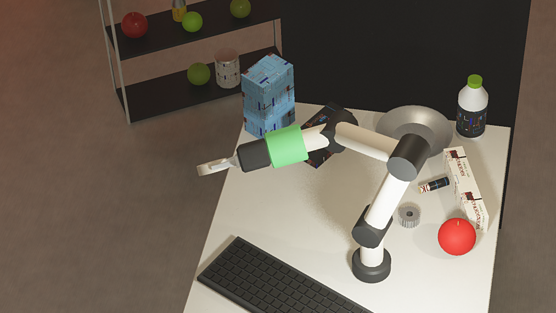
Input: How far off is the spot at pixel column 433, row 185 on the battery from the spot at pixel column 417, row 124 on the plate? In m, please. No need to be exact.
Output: Approximately 0.2 meters.
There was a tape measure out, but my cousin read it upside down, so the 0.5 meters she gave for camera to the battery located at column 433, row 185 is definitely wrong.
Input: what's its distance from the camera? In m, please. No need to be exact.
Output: Approximately 2.7 meters.
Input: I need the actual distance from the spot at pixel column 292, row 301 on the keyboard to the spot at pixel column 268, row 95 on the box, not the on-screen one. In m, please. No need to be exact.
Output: Approximately 0.5 meters.
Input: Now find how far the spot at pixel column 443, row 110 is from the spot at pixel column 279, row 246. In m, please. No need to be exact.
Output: Approximately 0.9 meters.
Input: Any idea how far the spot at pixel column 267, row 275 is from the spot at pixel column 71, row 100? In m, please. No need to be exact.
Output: Approximately 1.6 meters.
